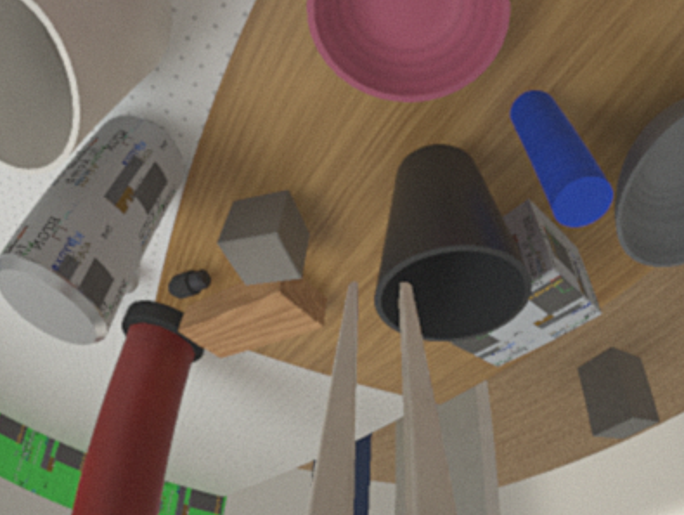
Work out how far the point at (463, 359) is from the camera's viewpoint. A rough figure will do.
40 centimeters
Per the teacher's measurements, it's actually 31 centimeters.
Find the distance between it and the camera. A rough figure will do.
31 centimeters
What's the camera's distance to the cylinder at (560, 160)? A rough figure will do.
12 centimeters
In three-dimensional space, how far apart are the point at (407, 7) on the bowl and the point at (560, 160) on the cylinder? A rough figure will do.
7 centimeters
